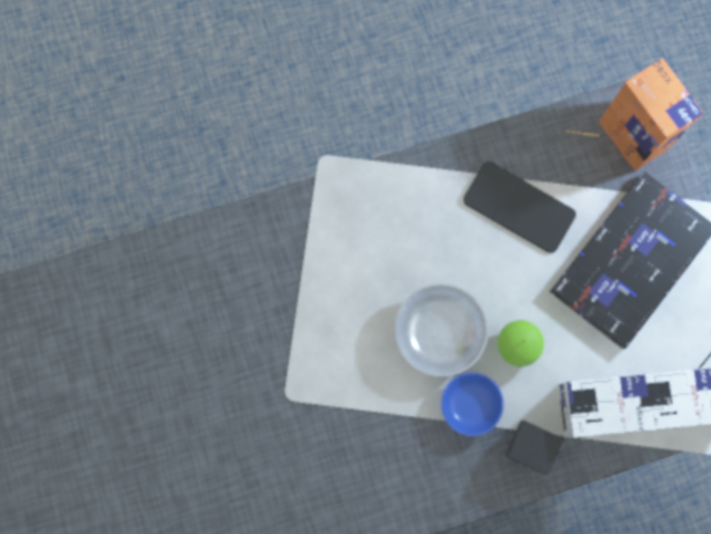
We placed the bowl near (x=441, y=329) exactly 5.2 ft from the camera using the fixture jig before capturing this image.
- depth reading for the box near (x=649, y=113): 4.7 ft
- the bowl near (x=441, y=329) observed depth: 5.2 ft
